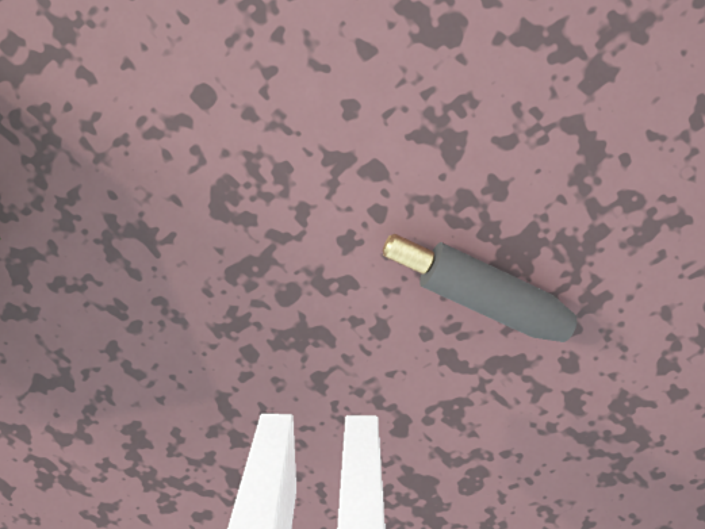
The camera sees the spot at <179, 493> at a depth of 22.5 centimetres.
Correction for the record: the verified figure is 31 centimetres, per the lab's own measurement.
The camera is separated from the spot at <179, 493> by 31 centimetres.
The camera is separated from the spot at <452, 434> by 28.3 centimetres.
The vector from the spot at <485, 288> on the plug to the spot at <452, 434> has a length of 7.2 centimetres.
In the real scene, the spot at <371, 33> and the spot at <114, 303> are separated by 12.5 centimetres, point to point.
